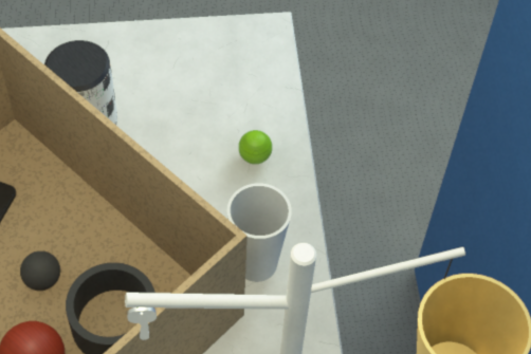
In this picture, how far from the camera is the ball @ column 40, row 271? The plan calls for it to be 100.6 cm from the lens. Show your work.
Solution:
Physical size ≈ 4.1 cm
Endpoints: (20, 270), (59, 270)
Apparent size = 59 - 20 = 39 px
Focal length ≈ 1060 px
Distance = focal length * physical size / apparent size = 1060 * 4.1 / 39 = 111.4 cm
